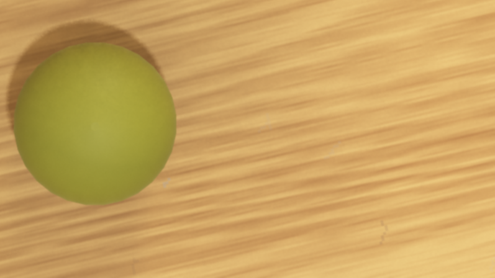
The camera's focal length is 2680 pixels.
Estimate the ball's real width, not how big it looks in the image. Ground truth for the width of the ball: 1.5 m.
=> 1.5 m can't be right. It looks like about 1.5 inches.
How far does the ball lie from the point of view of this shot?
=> 24.9 inches
